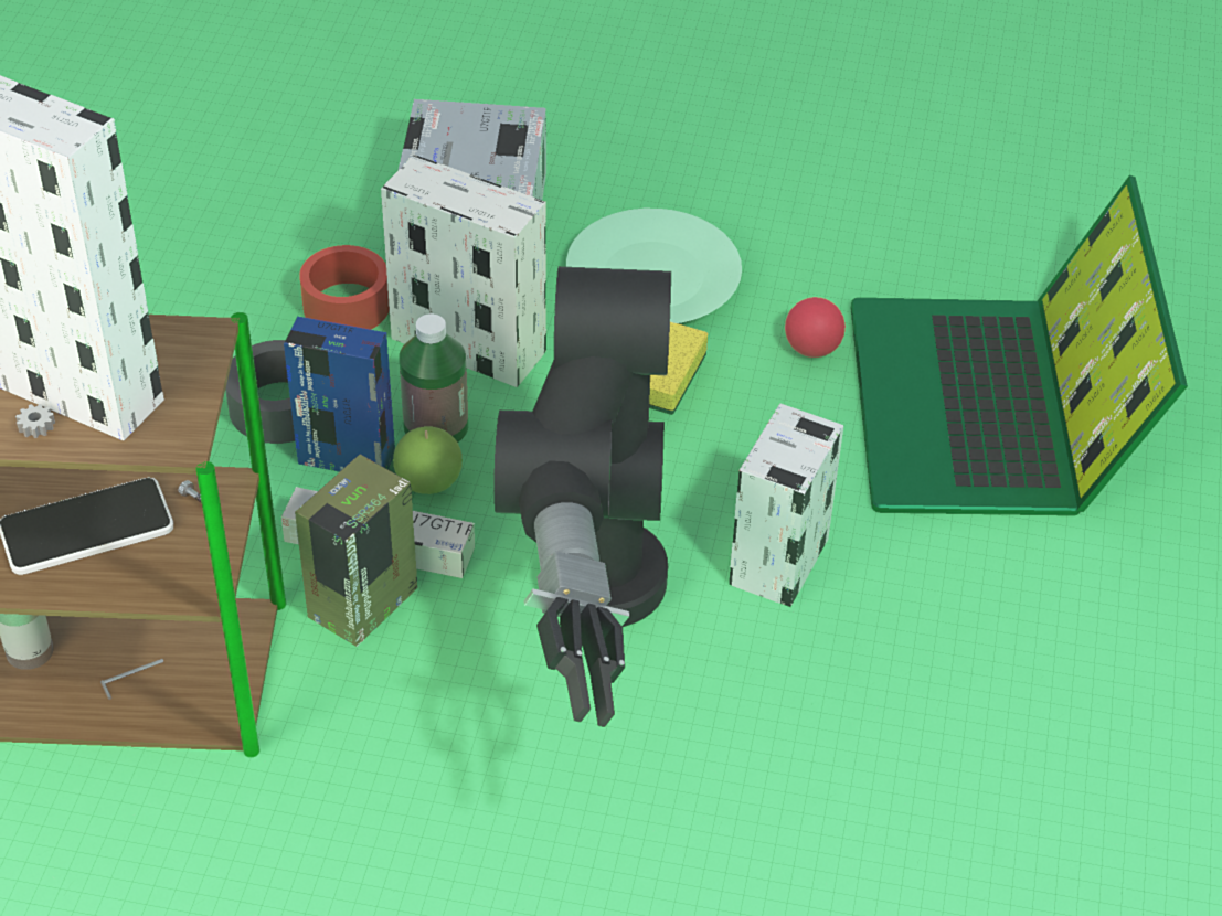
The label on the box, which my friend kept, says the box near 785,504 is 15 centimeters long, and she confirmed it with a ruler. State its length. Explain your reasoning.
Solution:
Real span ≈ 15.0 cm (given)
Answer: 15.0 cm
